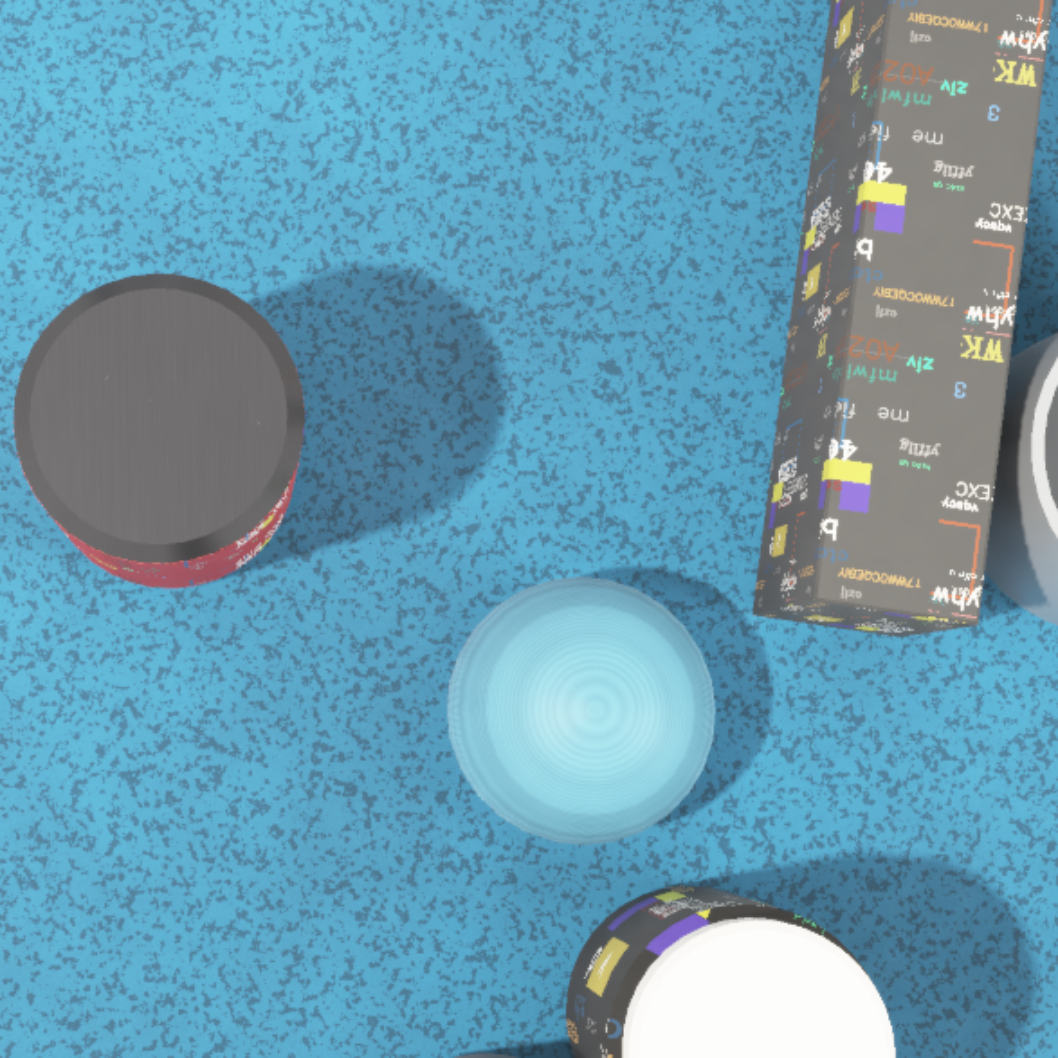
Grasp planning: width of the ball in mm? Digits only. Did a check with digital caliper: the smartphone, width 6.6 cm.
65

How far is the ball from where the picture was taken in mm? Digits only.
723

